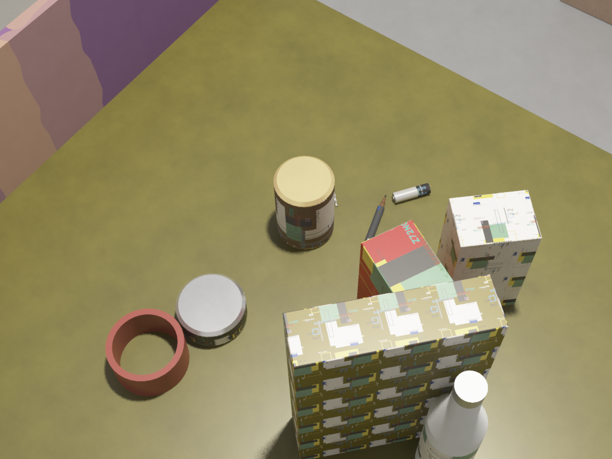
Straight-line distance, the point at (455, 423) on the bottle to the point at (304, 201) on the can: 332 mm.
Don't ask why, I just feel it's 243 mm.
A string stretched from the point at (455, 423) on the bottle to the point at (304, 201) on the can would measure 332 mm.
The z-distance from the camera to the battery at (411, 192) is 1162 mm.
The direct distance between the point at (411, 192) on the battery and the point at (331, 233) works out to 120 mm.
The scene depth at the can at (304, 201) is 1043 mm.
